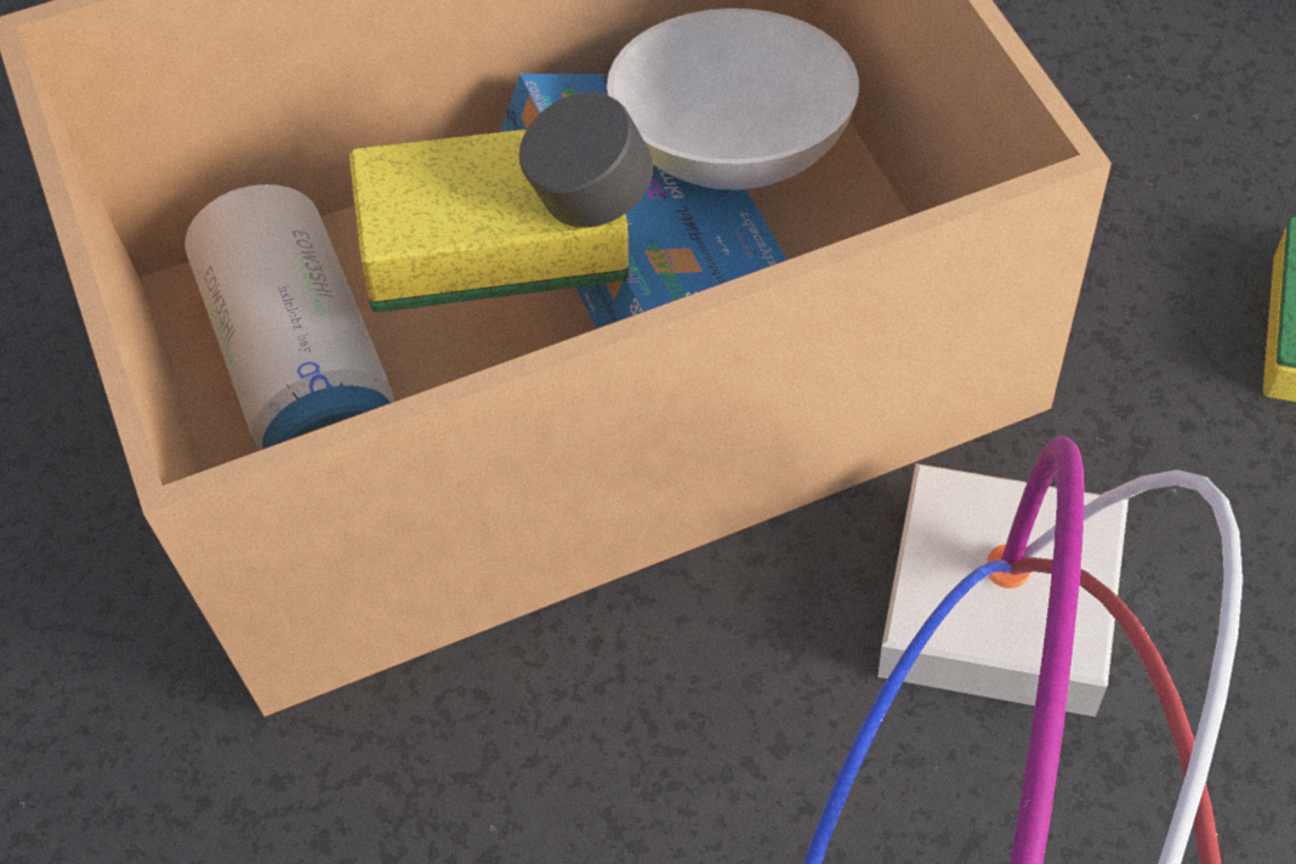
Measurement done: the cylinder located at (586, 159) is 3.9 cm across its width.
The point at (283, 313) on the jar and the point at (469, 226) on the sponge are 7.9 cm apart.
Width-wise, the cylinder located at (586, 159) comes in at 3.9 cm.
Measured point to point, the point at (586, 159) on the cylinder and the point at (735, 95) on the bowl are 13.6 cm apart.
